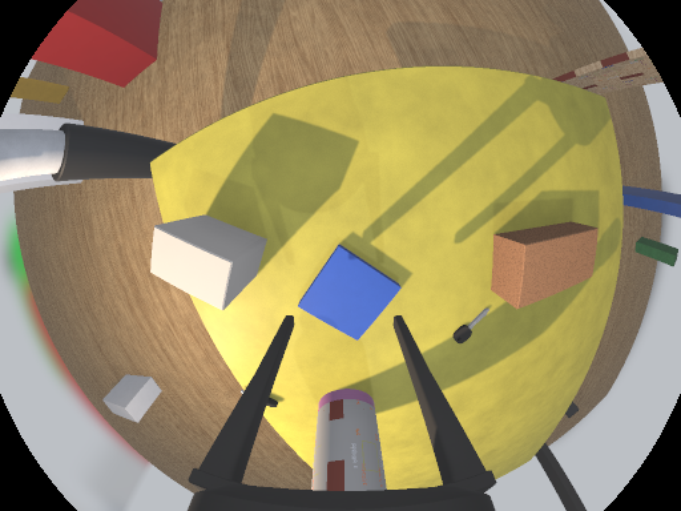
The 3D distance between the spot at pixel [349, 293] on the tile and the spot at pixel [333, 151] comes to 10.9 cm.
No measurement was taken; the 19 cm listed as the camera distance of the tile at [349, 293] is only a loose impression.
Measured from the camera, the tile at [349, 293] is 17.6 cm away.
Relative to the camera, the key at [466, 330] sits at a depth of 19.4 cm.
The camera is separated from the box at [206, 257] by 11.1 cm.
